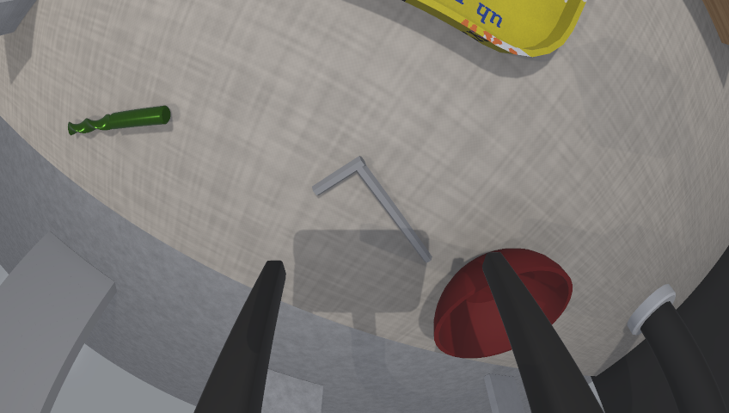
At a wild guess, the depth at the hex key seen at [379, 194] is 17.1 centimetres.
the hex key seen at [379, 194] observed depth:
14.2 centimetres
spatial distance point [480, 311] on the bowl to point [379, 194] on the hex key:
12.6 centimetres
